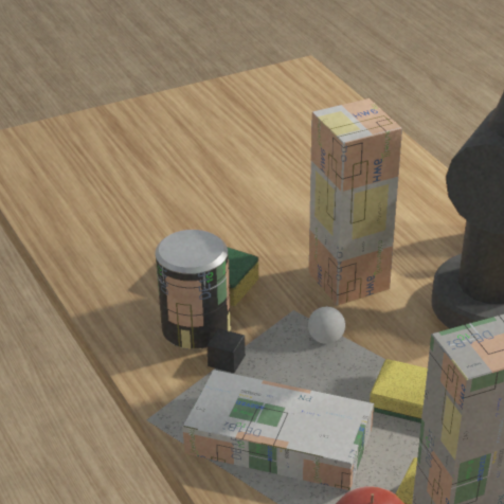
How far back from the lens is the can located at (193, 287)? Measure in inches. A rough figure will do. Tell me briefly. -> Approximately 46 inches.
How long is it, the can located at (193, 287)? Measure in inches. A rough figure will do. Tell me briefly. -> Roughly 5 inches at its longest.
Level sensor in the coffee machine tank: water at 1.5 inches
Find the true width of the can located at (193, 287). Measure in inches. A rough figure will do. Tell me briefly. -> The can located at (193, 287): about 3 inches.
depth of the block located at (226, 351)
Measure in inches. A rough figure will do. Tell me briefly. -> Roughly 47 inches.
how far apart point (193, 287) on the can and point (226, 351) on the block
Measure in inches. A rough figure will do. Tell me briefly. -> Roughly 3 inches in a straight line.
